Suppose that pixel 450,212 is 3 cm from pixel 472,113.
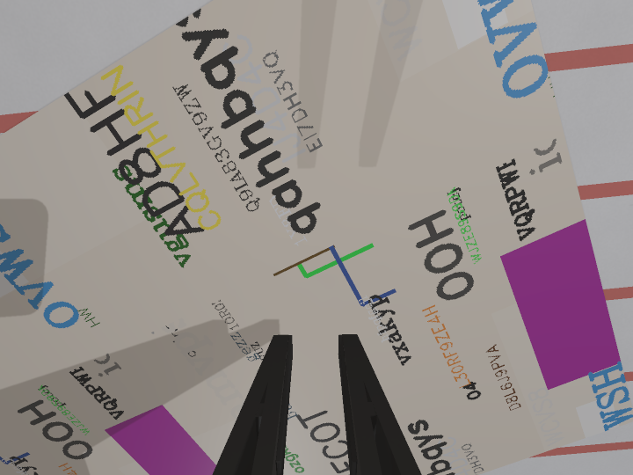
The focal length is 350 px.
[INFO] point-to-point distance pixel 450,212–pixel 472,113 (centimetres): 3
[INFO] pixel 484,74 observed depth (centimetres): 10
